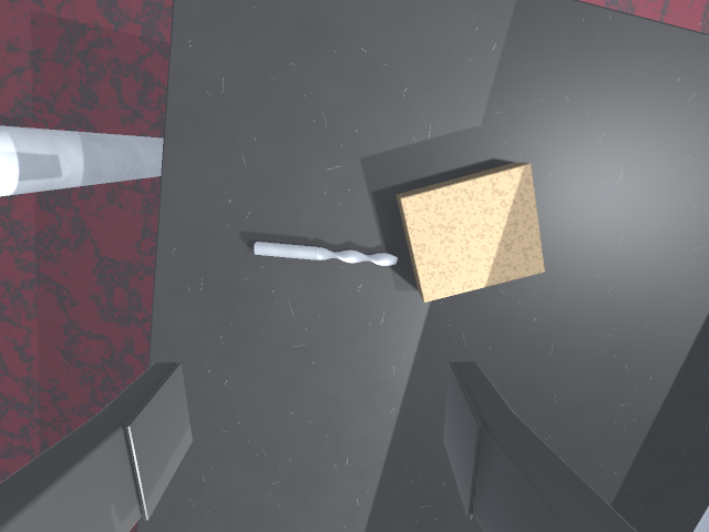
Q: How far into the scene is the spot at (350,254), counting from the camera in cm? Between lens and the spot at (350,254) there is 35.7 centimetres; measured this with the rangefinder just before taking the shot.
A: The distance between the lens and the spot at (350,254) is 35.7 centimetres.
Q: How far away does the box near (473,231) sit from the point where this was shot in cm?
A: The z-distance from the camera to the box near (473,231) is 33 centimetres.
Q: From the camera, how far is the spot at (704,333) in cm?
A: Relative to the camera, the spot at (704,333) sits at a depth of 39.5 centimetres.
